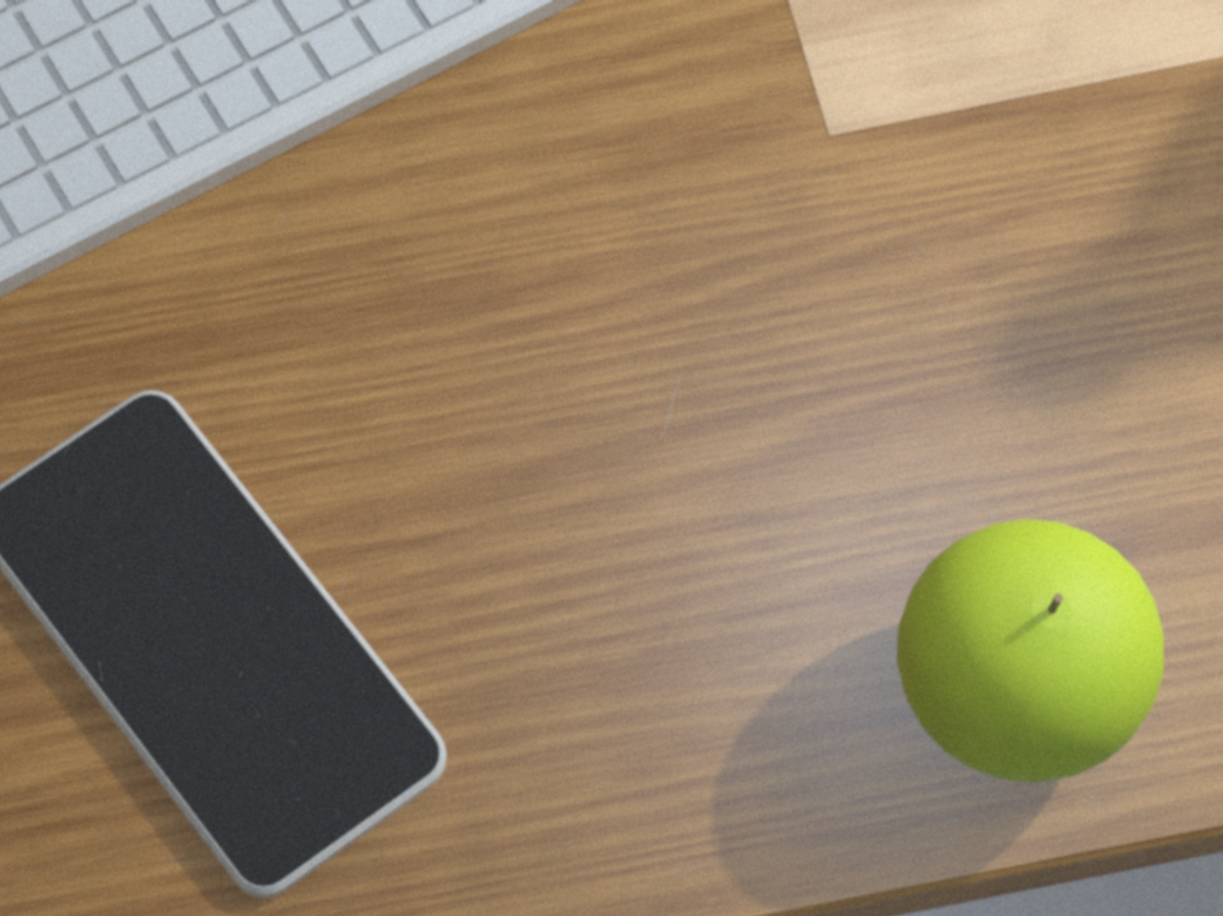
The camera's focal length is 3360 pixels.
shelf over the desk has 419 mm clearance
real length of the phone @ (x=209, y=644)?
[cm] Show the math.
Distance ≈ 103.1 cm
Opposite edges: (62, 443), (359, 838)
Size in the image = √((359 − 62)² + (838 − 443)²) = 494 px
Physical size = distance × size in the image ÷ focal length = 103.1 × 494 ÷ 3360 = 15.2 cm
